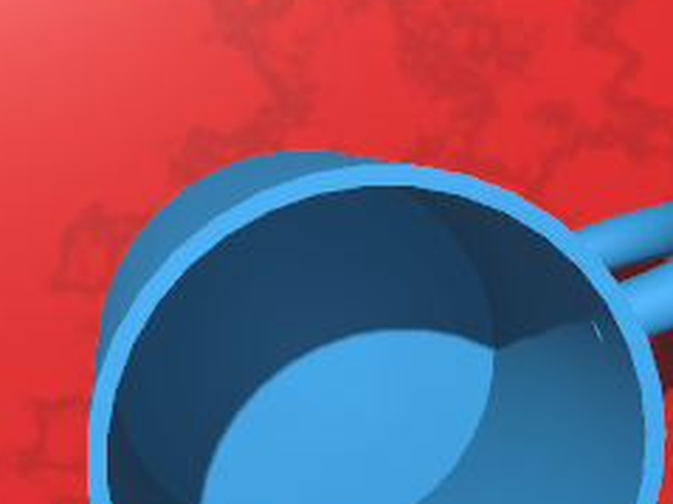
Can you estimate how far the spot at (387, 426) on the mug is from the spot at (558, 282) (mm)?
70 mm
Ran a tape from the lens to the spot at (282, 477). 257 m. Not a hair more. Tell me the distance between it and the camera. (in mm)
I think there's been a mix-up: it looks like 257 mm, not 257 m.
